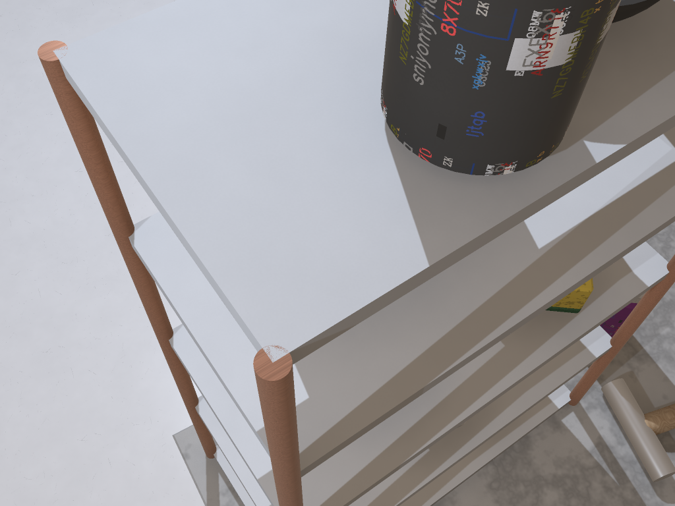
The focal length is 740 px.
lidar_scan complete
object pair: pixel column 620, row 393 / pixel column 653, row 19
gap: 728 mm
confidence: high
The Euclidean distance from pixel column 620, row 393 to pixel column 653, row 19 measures 728 mm.
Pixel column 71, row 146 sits 2488 mm from the camera.
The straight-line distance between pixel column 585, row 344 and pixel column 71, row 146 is 2039 mm.
